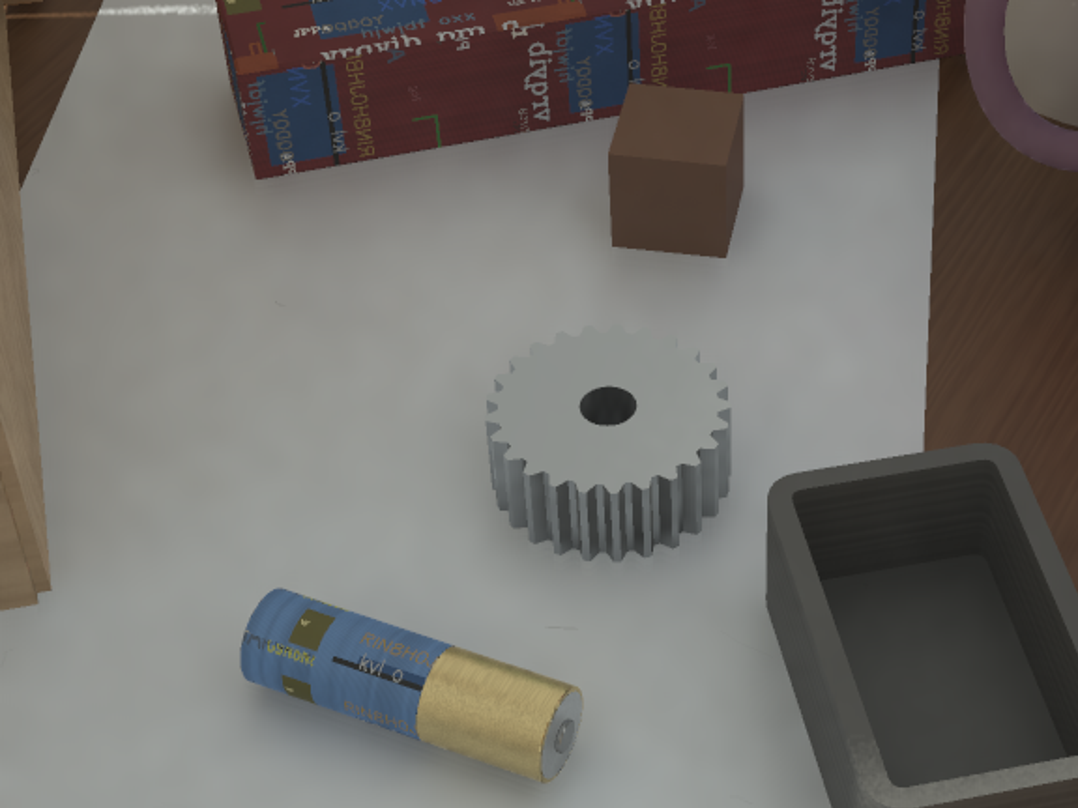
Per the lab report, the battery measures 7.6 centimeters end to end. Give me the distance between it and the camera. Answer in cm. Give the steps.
True size ≈ 7.6 cm, as given
Edges: (245, 629), (576, 739)
Apparent size = √((576 - 245)² + (739 - 629)²) = 349 px
Focal length ≈ 2490 px
Distance = focal length · true size / apparent size = 2490 · 7.6 / 349 = 54.2 cm
